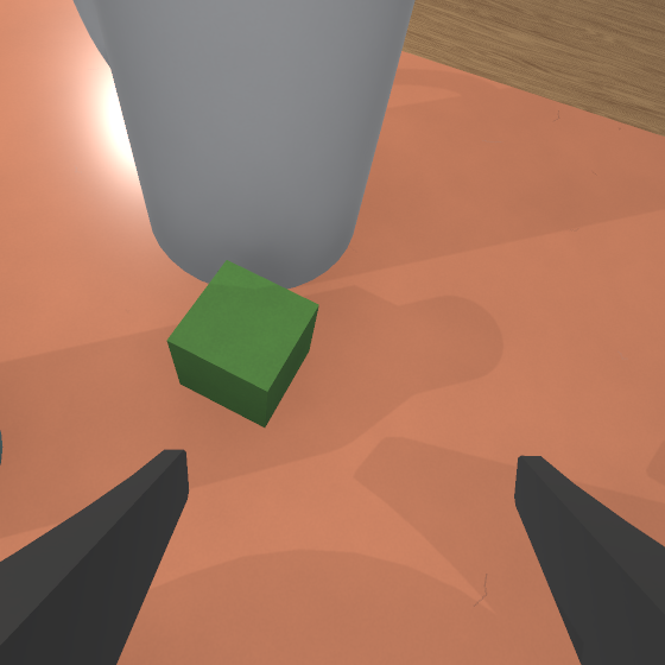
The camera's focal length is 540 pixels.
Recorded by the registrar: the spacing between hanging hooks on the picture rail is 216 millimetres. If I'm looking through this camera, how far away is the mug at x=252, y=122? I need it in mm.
122 millimetres
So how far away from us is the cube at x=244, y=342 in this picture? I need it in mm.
143 millimetres
